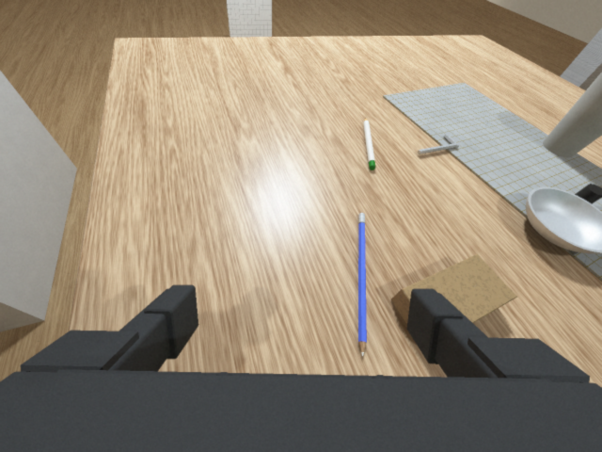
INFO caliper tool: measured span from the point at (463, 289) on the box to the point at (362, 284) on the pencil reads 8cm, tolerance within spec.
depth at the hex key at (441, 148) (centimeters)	35
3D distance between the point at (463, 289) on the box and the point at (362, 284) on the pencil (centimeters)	8
